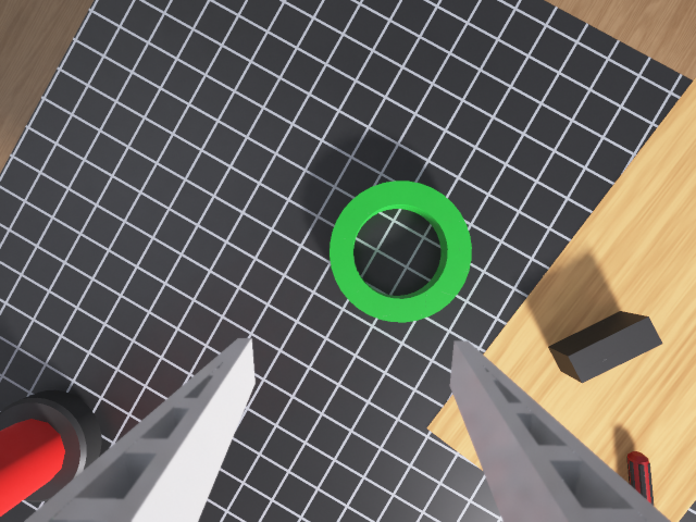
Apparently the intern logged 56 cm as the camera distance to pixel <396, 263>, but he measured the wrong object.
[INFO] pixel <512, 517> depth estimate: 6.7 cm.
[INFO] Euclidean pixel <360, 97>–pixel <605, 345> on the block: 28.2 cm.
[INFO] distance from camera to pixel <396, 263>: 30.5 cm.
